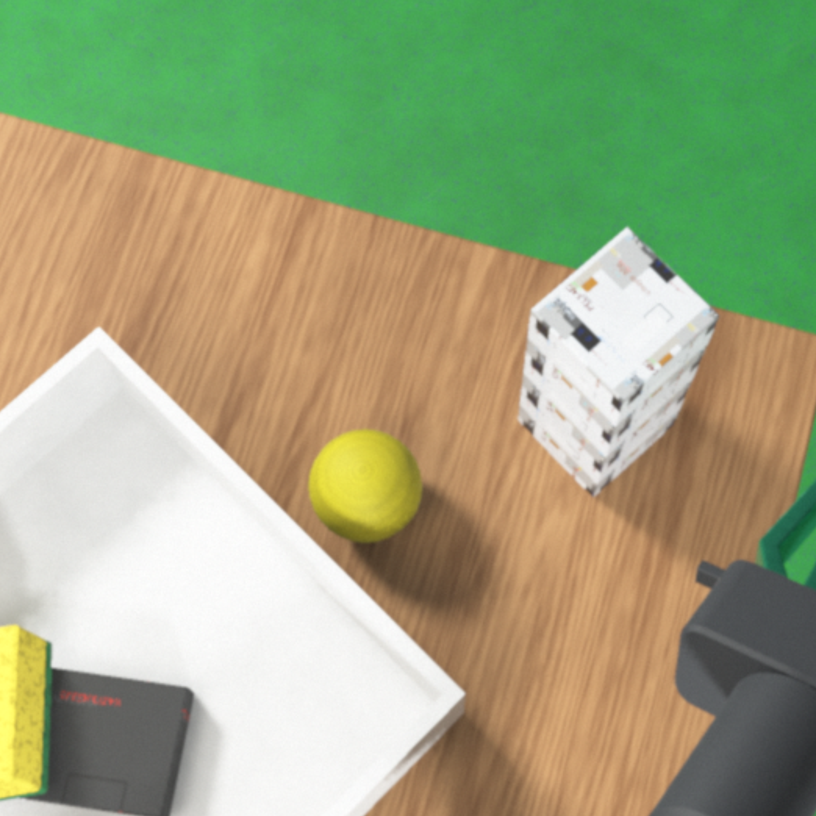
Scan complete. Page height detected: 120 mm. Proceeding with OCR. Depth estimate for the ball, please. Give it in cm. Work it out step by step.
Actual span ≈ 6.5 cm
Edge pixels: (308, 486), (421, 486)
Span in pixels = 421 - 308 = 113 px
Focal length ≈ 1560 px
Depth = focal length · actual span / span in pixels = 1560 · 6.5 / 113 = 89.7 cm
